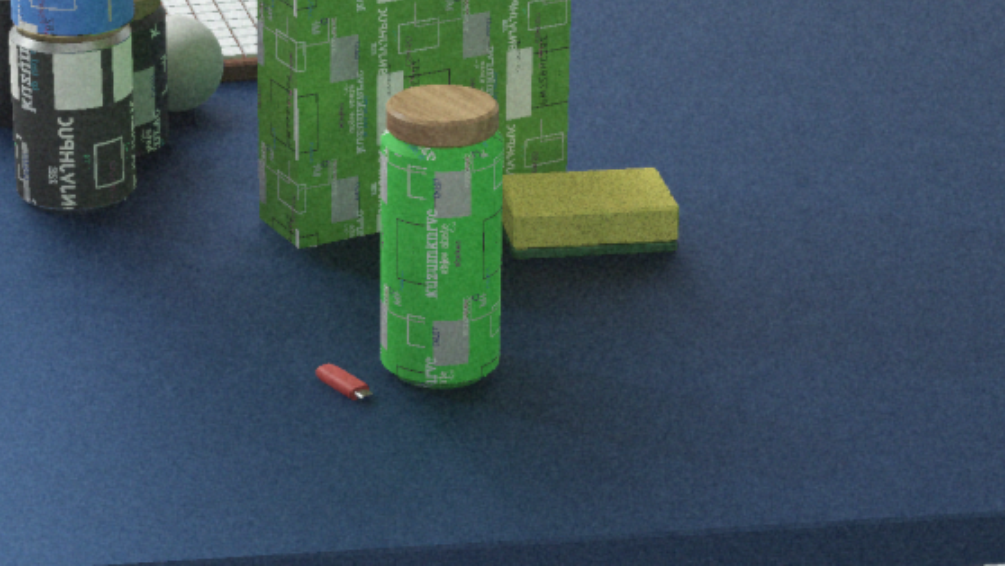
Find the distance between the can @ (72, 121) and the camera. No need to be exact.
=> 1.7 meters
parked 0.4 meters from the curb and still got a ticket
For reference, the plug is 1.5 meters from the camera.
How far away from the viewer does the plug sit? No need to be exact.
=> 1.5 meters
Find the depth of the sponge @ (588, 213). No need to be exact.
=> 1.7 meters
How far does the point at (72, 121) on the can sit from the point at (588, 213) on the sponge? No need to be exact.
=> 0.3 meters
